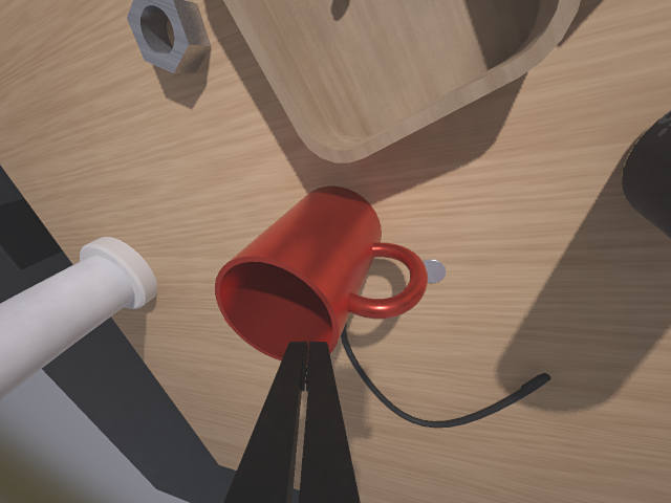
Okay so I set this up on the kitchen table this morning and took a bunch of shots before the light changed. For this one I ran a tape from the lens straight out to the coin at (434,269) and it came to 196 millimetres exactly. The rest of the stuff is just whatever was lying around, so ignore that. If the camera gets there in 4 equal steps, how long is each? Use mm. 49
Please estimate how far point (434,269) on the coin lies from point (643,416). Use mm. 173
